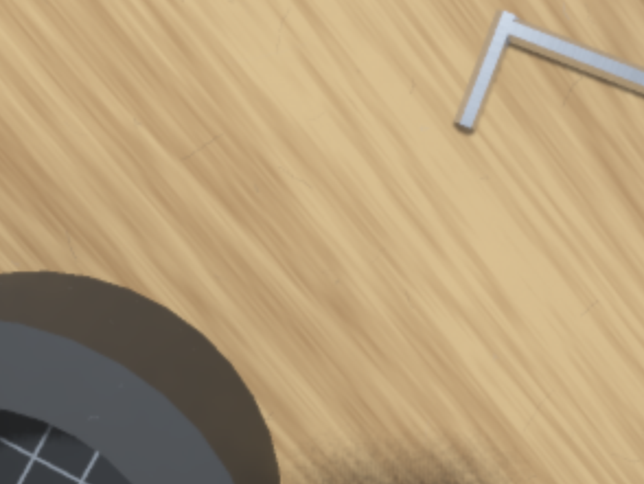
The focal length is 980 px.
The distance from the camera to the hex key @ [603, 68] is 21 centimeters.
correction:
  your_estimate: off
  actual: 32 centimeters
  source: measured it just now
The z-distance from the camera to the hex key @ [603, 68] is 32 centimeters.
